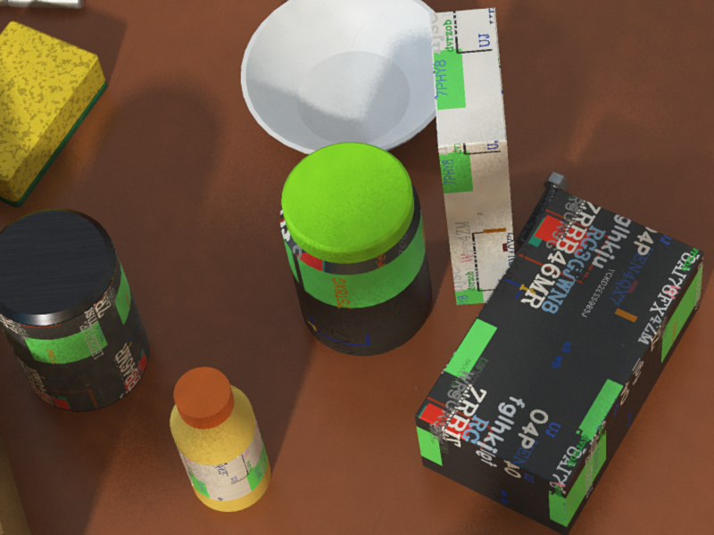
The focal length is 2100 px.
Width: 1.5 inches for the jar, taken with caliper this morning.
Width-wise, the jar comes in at 1.5 inches.
